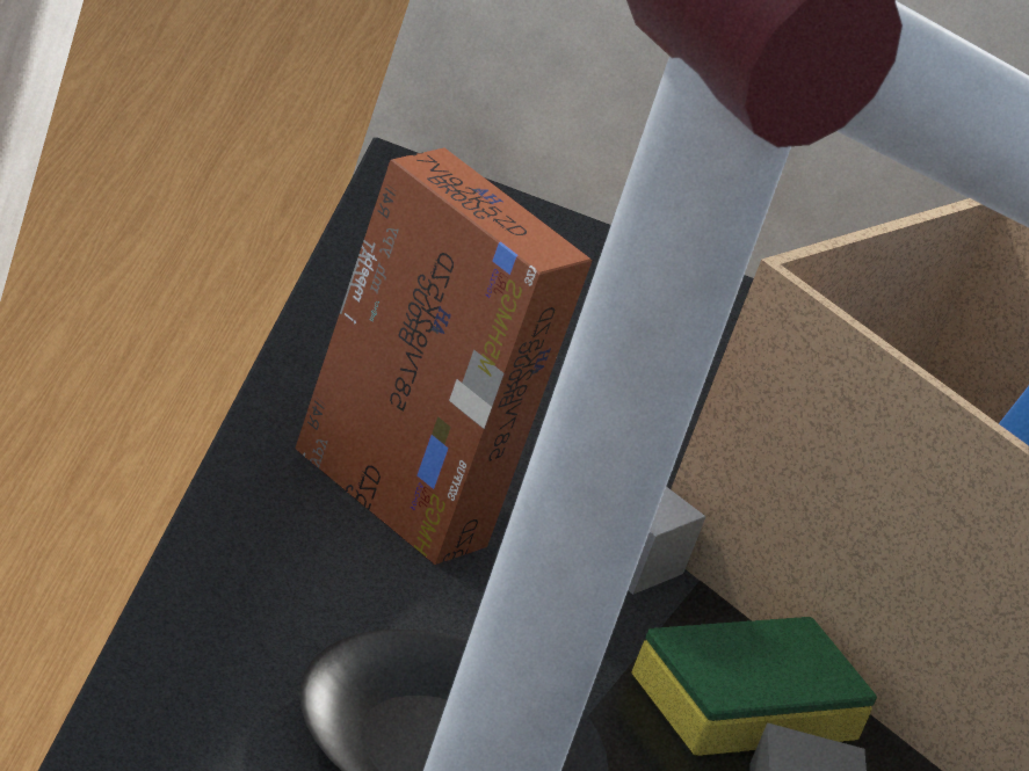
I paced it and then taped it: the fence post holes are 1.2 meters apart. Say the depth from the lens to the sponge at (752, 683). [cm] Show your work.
Physical span: about 10.5 cm
Edge pixels: (648, 693), (861, 677)
Span in the image = sqrt((861 - 648)^2 + (693 - 677)^2) = 214 px
Focal length: about 3890 px
Distance = focal length * physical span / span in the image = 3890 * 10.5 / 214 = 190.9 cm
